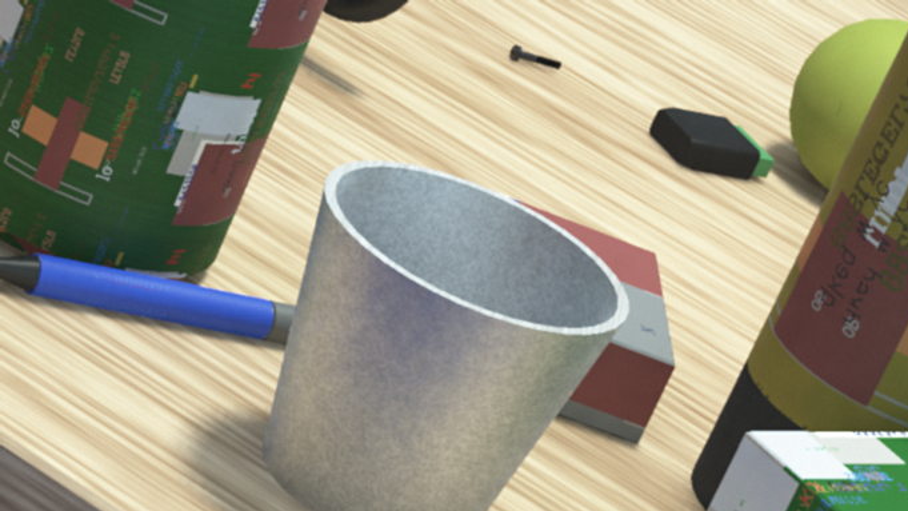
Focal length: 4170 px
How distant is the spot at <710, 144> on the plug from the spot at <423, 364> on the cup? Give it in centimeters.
40.4 cm

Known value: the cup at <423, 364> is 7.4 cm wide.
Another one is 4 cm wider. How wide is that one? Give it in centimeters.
11.4 cm

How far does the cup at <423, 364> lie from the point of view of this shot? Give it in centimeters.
105.5 cm

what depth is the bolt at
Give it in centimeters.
146.7 cm

